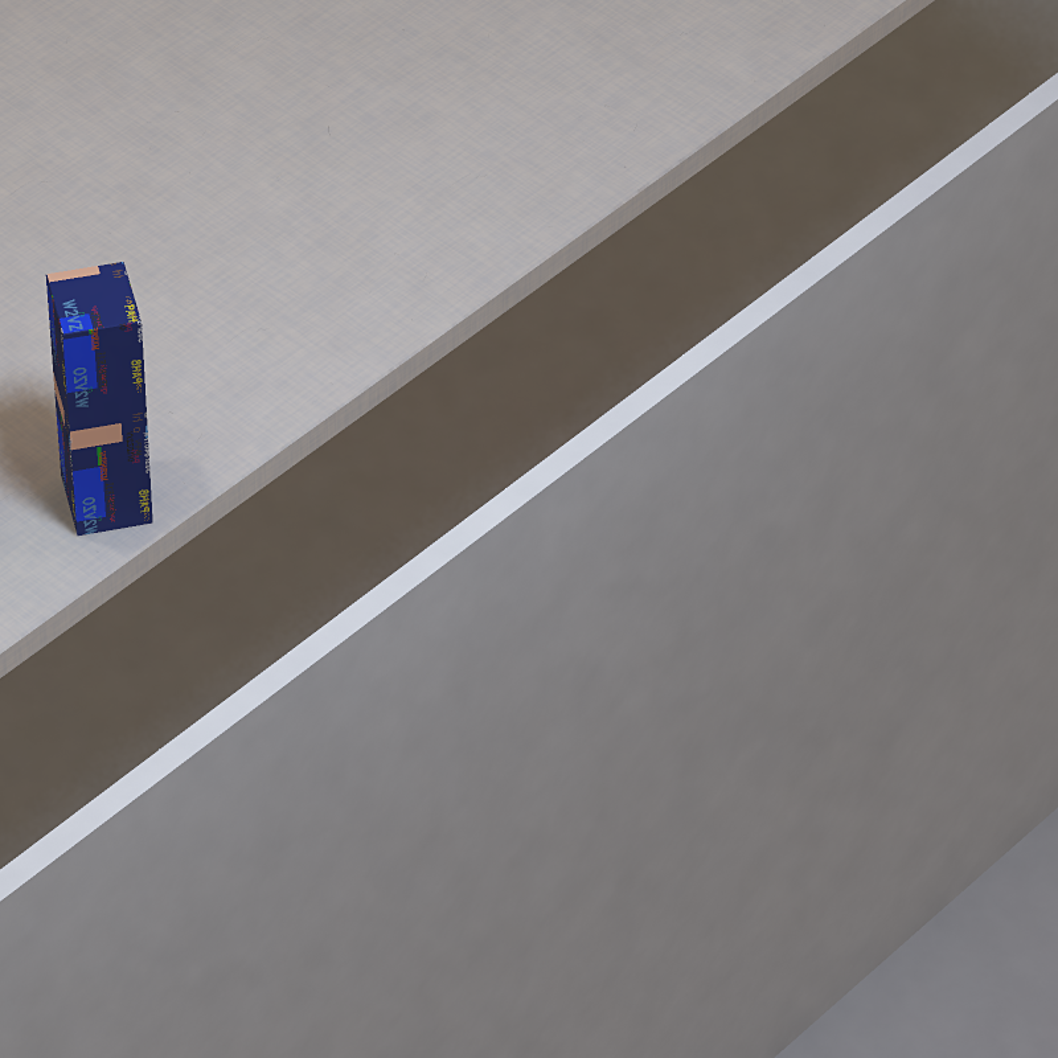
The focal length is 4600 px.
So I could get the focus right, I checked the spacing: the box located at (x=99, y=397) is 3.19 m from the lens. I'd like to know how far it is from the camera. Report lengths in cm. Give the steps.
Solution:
Depth = 319.0 cm (given)
Answer: 319.0 cm
